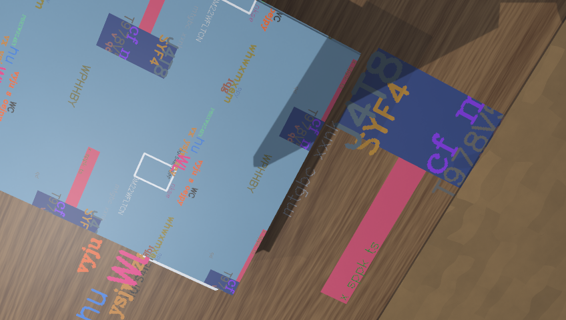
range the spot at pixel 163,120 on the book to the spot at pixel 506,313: 43 inches
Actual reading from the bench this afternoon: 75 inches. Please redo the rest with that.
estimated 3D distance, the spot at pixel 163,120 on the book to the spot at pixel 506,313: 75 inches
